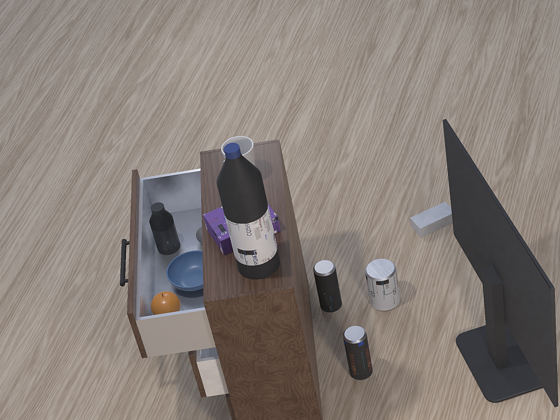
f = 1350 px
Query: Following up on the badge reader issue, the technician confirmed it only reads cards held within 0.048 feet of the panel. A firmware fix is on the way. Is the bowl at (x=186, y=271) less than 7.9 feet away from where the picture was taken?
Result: no
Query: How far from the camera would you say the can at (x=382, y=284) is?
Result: 10.4 feet
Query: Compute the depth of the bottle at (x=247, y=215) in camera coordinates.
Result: 8.6 feet
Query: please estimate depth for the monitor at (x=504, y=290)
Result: 9.4 feet
